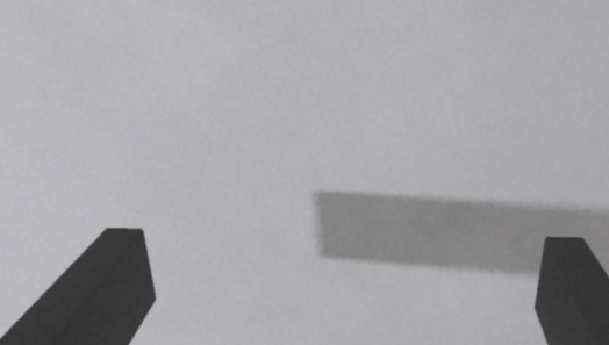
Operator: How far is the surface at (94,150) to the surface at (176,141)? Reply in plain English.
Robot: Straight-line distance, the surface at (94,150) to the surface at (176,141): 2.3 cm.
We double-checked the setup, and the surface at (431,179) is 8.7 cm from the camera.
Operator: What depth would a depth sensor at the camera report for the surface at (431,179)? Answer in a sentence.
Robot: The surface at (431,179) has a depth from the camera of 8.7 cm.
